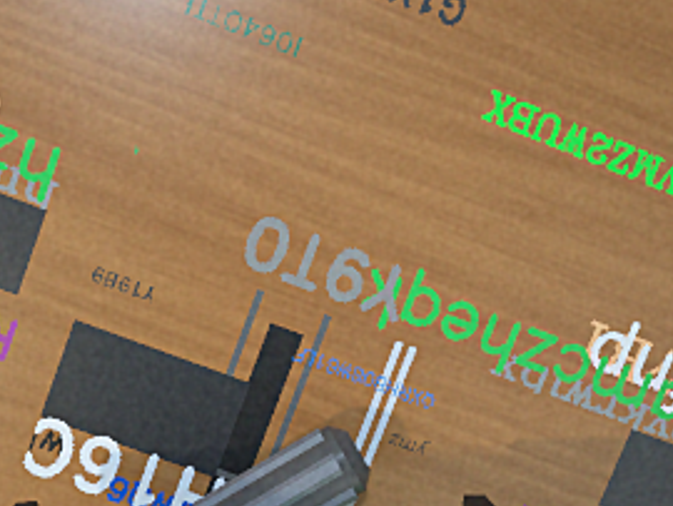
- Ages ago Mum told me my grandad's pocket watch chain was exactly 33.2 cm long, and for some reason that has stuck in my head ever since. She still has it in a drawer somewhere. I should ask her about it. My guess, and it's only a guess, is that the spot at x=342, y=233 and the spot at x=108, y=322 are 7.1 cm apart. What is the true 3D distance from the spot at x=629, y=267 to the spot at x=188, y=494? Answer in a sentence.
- They're about 11.2 cm apart.
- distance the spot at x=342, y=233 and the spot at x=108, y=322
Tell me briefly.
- Just about 5.5 cm.
